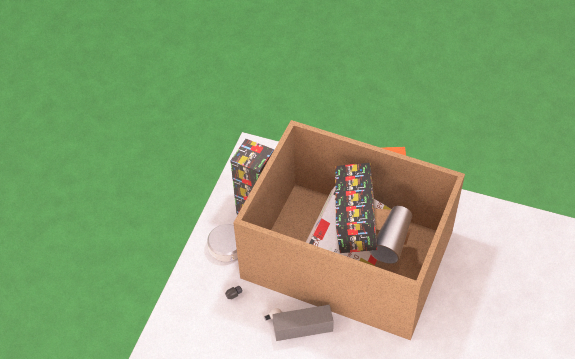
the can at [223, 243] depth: 2 m.
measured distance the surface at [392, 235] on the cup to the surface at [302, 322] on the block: 0.3 m.
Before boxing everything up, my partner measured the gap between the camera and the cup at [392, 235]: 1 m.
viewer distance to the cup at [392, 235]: 1 m.
